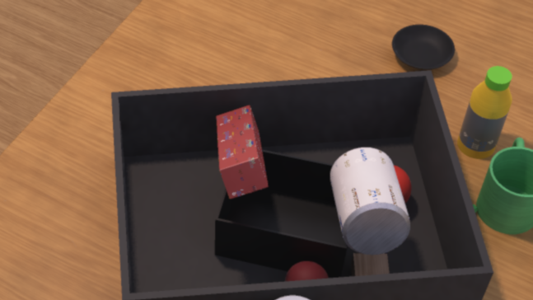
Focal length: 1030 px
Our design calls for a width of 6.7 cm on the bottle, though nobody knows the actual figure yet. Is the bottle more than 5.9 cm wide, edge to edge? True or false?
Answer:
false
